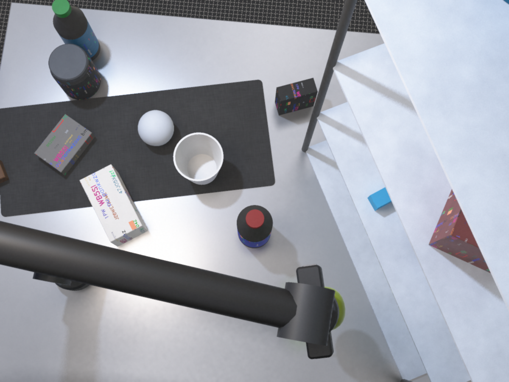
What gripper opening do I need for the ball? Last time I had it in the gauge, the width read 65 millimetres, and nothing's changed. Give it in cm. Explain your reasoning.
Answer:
Physical span ≈ 6.5 cm (as stated)
No estimate is needed, so the answer is 6.5 cm.
